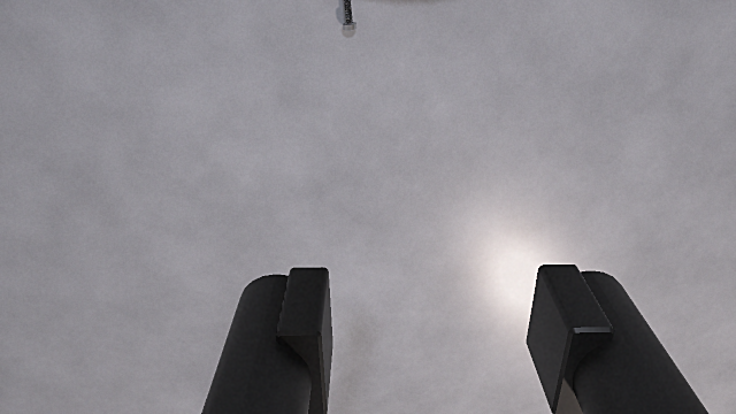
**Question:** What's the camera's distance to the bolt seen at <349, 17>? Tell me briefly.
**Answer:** Maybe 289 millimeters.

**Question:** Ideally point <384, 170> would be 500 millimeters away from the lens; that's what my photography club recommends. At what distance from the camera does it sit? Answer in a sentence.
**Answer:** I'd say 345 millimeters.

